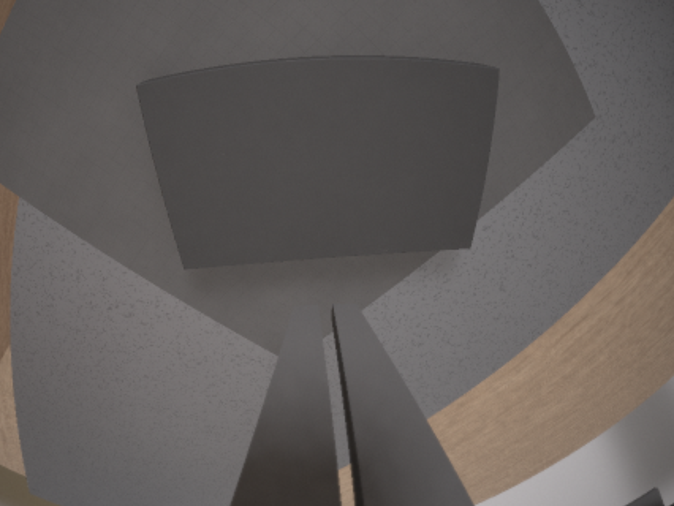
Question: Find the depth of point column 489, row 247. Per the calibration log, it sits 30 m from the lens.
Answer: 30 m can't be right. It looks like about 30.4 cm.

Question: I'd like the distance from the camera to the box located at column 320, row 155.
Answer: 21.5 cm

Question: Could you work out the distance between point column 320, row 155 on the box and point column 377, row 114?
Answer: 4.3 cm

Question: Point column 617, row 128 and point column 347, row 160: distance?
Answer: 26 cm

